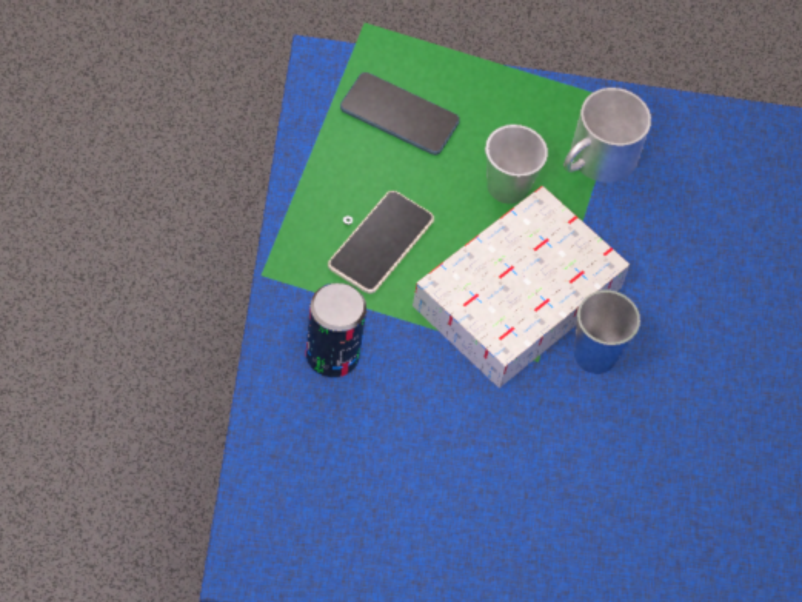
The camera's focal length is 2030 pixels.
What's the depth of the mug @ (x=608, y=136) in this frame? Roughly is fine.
The distance between the lens and the mug @ (x=608, y=136) is 9 ft.

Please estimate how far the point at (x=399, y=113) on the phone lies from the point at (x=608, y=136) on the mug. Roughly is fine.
Measured point to point, the point at (x=399, y=113) on the phone and the point at (x=608, y=136) on the mug are 1 ft apart.

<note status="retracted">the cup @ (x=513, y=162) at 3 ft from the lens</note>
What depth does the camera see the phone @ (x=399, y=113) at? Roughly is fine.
The z-distance from the camera to the phone @ (x=399, y=113) is 9 ft.

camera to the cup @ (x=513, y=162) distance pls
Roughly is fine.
The camera is separated from the cup @ (x=513, y=162) by 9 ft.

